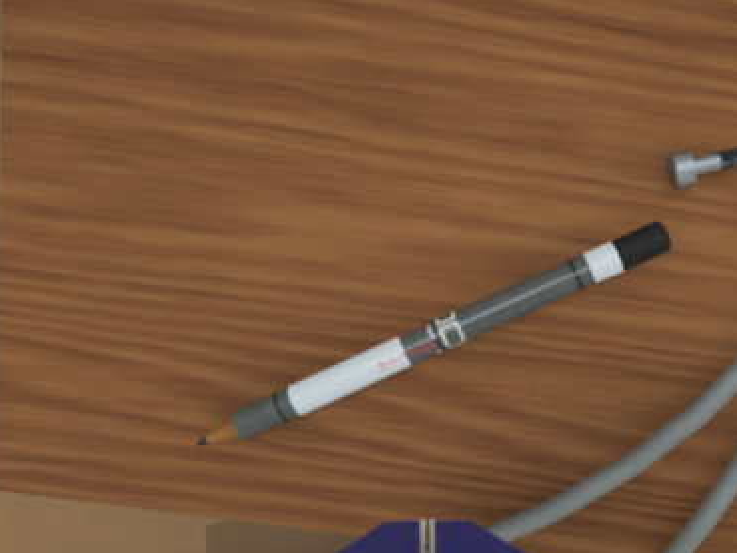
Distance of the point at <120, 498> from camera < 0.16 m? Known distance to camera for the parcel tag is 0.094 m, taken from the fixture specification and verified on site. No
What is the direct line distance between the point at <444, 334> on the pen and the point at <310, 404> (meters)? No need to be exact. 0.04
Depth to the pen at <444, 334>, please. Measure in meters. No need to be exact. 0.24
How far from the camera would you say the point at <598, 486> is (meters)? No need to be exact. 0.25
